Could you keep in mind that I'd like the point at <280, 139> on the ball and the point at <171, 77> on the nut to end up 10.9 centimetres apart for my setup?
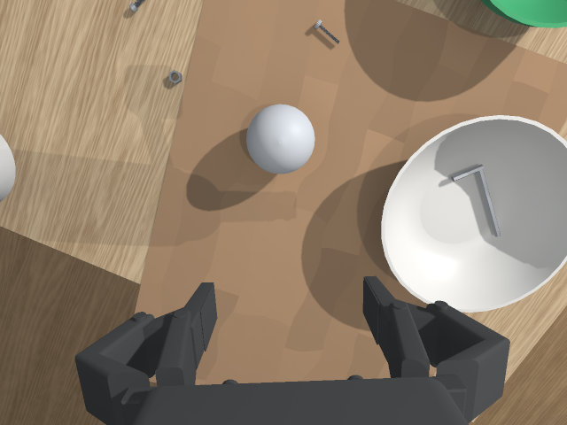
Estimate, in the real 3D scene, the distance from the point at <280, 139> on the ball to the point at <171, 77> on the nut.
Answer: 12 centimetres.
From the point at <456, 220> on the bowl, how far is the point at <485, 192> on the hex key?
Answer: 3.6 centimetres.
